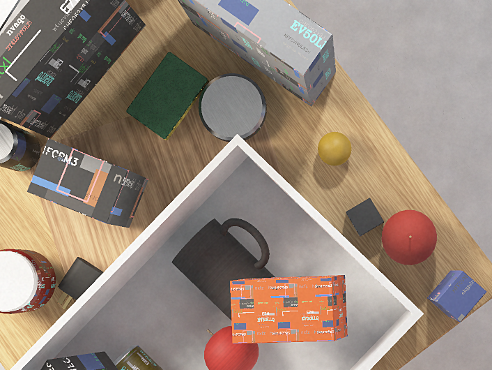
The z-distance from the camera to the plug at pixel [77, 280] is 179 centimeters.
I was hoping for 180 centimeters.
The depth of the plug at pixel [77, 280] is 179 centimeters.
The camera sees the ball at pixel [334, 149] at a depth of 178 centimeters.
